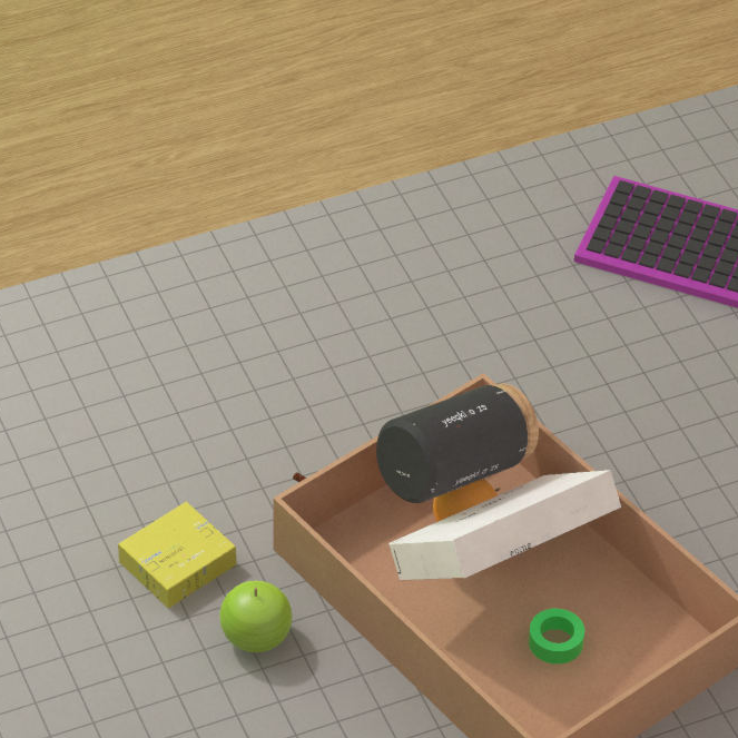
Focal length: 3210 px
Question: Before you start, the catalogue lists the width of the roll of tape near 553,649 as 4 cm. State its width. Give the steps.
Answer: Real span = 4.0 cm (your figure)
So the width is 4.0 cm.
